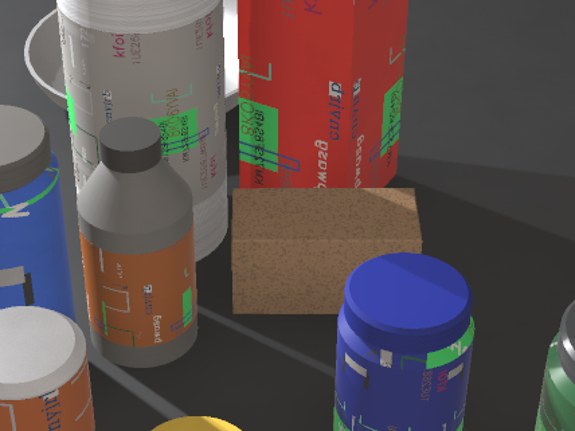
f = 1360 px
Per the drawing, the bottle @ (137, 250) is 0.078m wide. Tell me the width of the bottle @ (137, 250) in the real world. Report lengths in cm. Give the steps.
Actual size = 7.8 cm (given)
Answer: 7.8 cm
